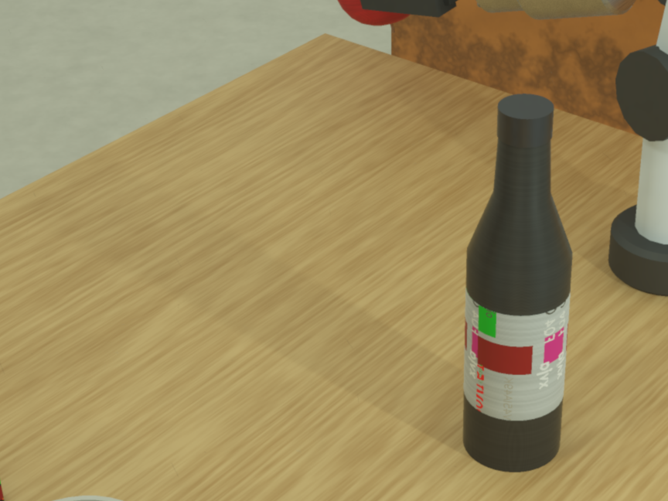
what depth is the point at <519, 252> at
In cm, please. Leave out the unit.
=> 81
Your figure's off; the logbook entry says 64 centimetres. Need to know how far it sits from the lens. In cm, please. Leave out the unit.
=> 64
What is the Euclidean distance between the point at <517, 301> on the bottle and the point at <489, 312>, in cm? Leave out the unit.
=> 1.5
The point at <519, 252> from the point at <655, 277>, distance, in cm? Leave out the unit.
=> 19.9
